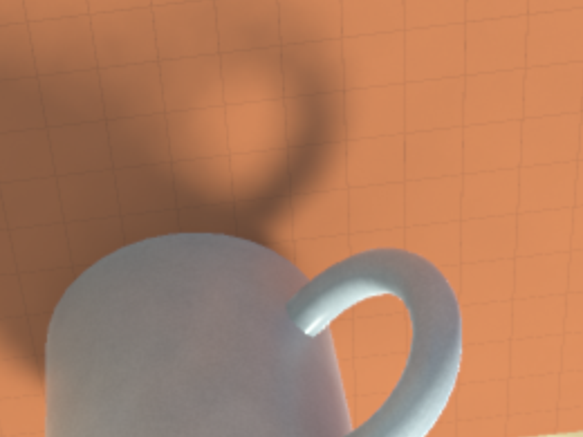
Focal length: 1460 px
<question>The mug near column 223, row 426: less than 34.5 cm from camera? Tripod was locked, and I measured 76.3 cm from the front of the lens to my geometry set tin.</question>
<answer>Yes</answer>
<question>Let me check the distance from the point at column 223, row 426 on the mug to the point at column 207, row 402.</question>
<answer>Around 0.8 cm</answer>
